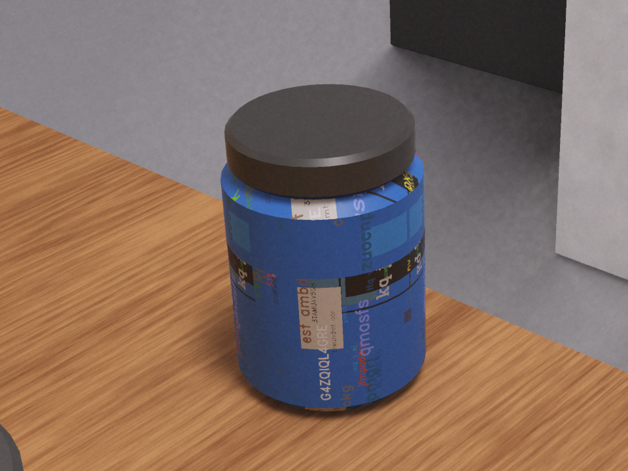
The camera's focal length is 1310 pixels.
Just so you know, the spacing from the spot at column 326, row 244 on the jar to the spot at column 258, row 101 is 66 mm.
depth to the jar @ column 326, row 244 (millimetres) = 437
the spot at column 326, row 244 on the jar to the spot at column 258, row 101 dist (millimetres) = 66
